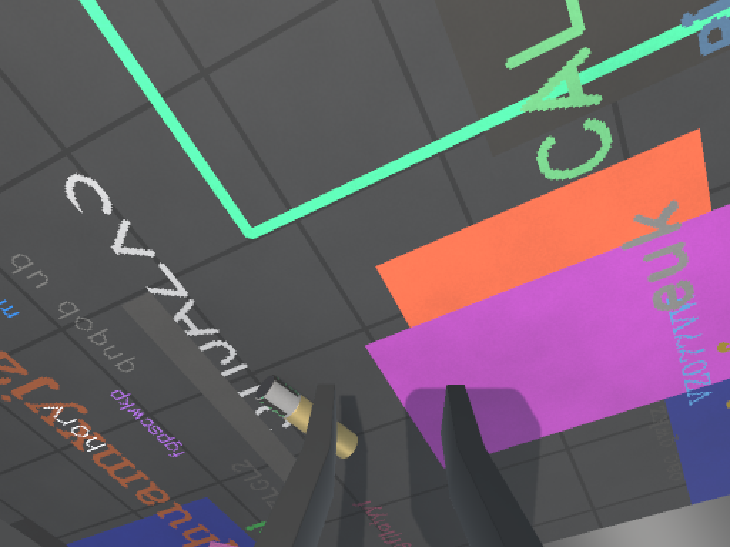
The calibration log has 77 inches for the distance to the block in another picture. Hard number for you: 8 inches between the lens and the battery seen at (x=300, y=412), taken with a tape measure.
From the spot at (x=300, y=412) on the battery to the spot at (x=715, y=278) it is 6 inches.
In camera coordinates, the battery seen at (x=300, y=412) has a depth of 8 inches.
